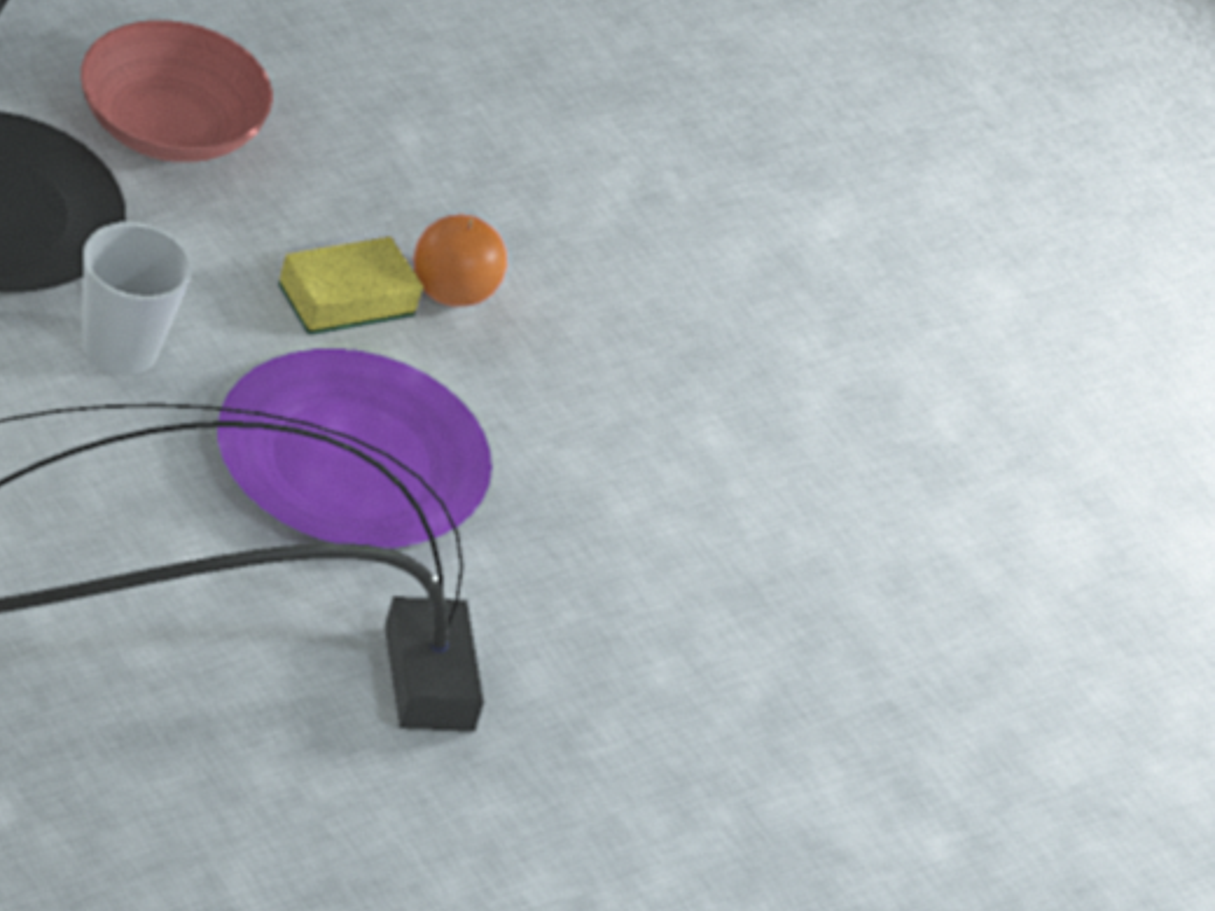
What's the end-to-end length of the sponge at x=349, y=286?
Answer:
about 11 cm
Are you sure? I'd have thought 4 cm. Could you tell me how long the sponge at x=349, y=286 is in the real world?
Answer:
about 11 cm
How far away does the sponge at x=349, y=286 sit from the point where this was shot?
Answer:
about 405 cm
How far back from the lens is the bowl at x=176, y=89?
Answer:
about 422 cm
